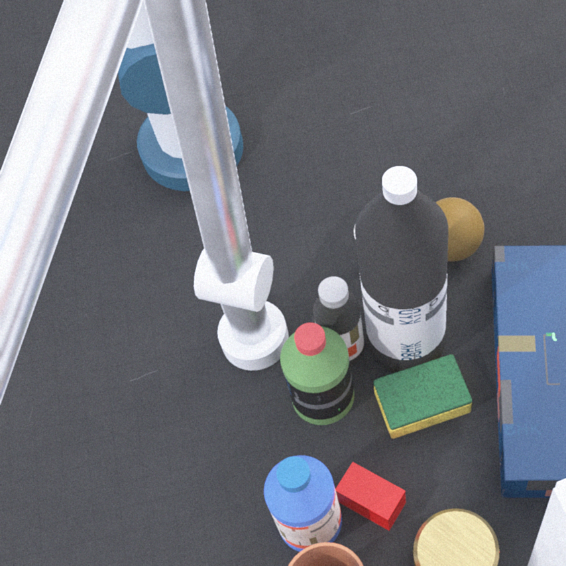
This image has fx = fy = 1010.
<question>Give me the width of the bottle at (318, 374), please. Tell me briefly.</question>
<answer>0.065 m</answer>
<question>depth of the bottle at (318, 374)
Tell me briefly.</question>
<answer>Estimated at 1.006 m.</answer>
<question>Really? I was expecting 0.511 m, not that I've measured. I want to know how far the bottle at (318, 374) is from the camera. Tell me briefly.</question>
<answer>Approximately 1.006 m.</answer>
